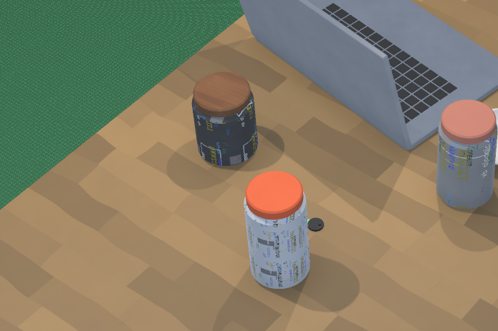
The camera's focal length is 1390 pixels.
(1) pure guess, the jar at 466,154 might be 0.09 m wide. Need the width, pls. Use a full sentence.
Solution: The physical width of the jar at 466,154 comes out to 0.07 m.
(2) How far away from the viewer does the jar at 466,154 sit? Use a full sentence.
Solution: The depth of the jar at 466,154 is 1.76 m.
